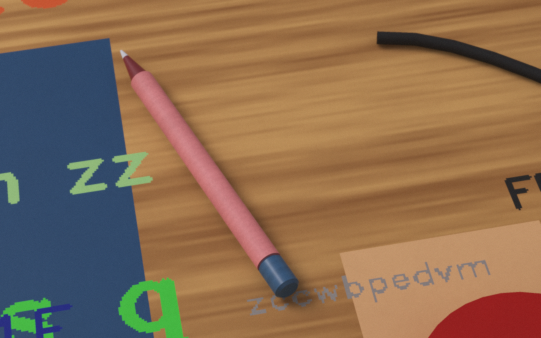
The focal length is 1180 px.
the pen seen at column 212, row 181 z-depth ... 0.401 meters
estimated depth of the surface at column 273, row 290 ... 0.377 meters
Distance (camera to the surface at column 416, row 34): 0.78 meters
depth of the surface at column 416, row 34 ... 0.78 meters
